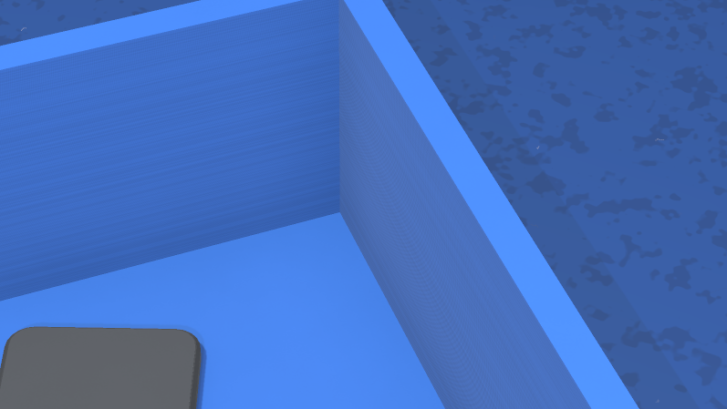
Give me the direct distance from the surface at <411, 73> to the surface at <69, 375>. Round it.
0.18 m
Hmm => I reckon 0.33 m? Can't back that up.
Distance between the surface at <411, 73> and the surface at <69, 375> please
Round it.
0.18 m
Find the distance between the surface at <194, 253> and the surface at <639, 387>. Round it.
0.19 m
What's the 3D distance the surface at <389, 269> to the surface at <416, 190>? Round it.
0.07 m
